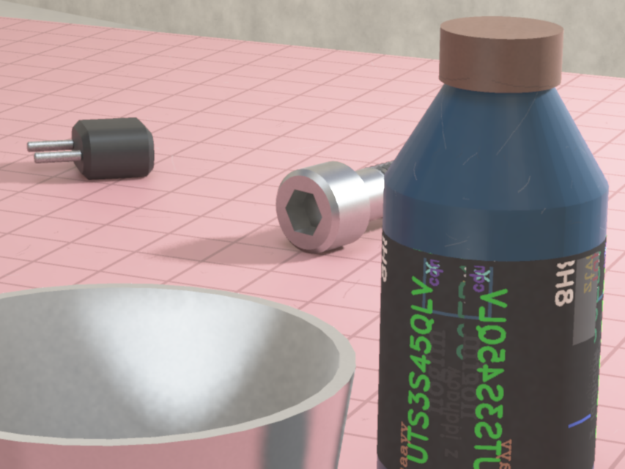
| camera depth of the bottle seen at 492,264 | 52 cm |
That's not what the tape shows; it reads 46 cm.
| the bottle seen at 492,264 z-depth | 46 cm |
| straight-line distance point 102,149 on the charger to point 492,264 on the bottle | 33 cm |
